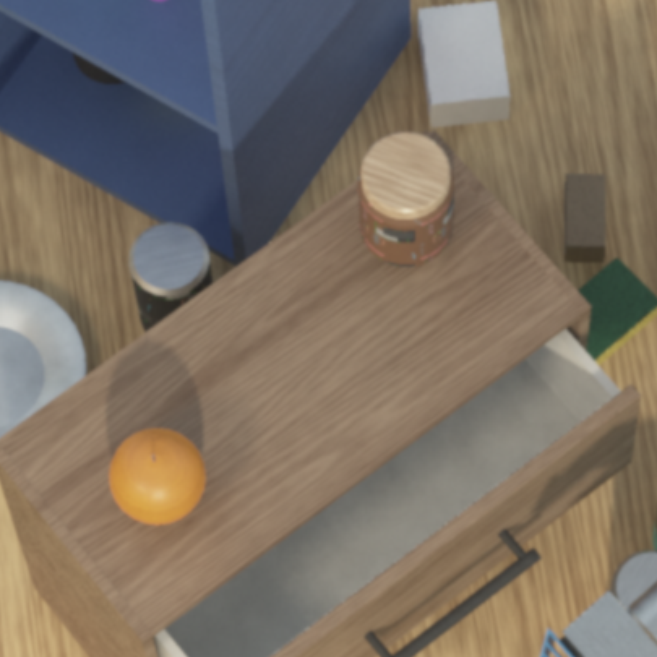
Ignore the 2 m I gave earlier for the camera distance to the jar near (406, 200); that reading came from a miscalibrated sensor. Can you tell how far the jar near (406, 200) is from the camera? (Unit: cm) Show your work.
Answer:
Real size ≈ 7.0 cm
Opposite edges: (359, 199), (453, 199)
Apparent size = 453 − 359 = 94 px
Focal length ≈ 3510 px
Depth = focal length × real size / apparent size = 3510 × 7.0 / 94 = 261.4 cm
